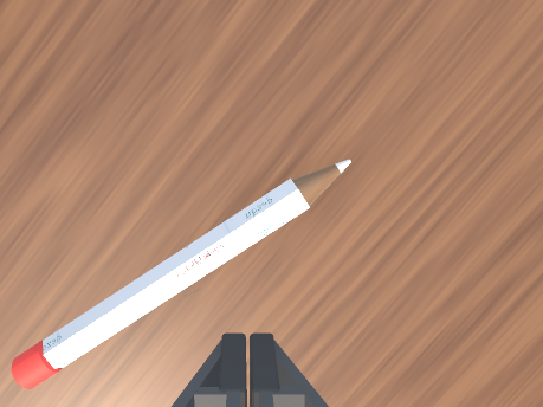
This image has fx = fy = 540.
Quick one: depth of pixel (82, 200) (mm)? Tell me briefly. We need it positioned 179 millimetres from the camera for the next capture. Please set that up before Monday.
About 153 millimetres from the camera.
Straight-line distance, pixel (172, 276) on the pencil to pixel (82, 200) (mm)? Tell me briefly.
Close to 34 millimetres.
